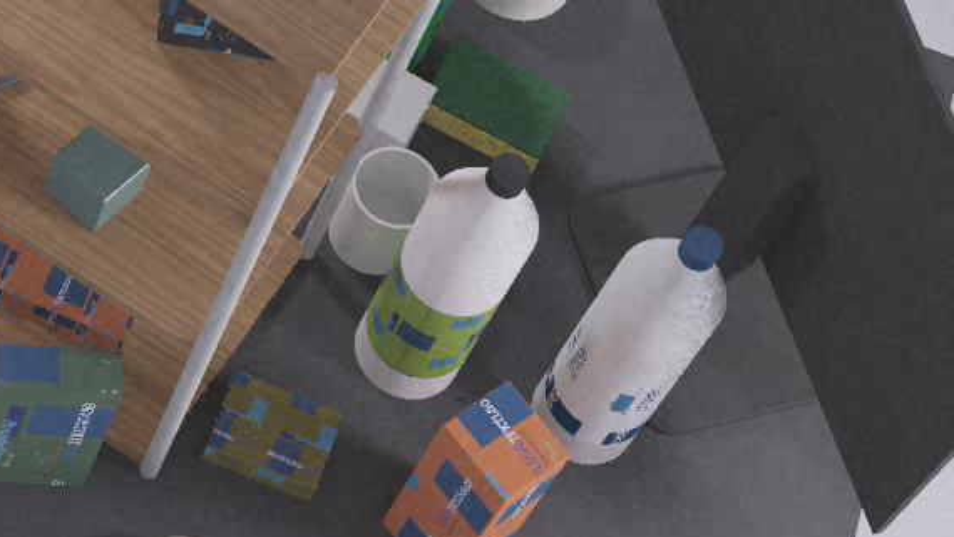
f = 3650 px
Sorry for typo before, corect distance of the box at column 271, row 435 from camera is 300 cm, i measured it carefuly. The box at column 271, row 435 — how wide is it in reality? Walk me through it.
Distance from the camera = 300.0 cm (your figure)
Edges: (217, 414), (326, 457)
Apparent size = sqrt((326 - 217)**2 + (457 - 414)**2) = 117 px
True size = distance from the camera * apparent size / focal length = 300.0 * 117 / 3650 = 9.6 cm
